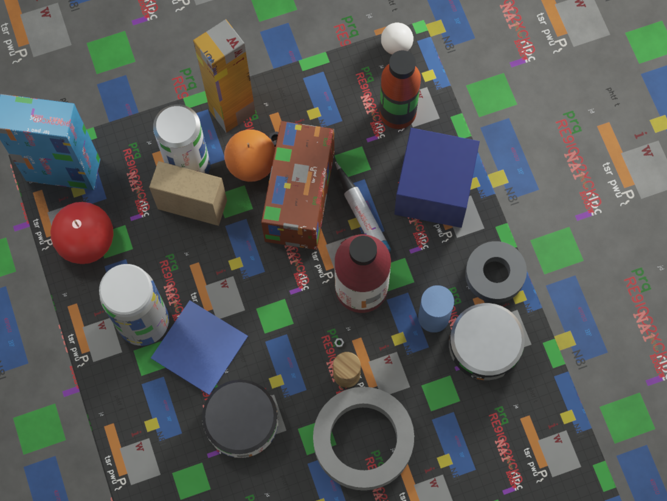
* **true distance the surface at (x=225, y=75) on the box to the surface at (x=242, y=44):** 0.05 m
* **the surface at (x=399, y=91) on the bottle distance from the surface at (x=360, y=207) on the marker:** 0.15 m
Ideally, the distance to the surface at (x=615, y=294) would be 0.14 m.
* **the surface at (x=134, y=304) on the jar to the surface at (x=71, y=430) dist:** 0.99 m
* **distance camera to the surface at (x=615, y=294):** 2.47 m
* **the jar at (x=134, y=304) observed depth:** 1.48 m
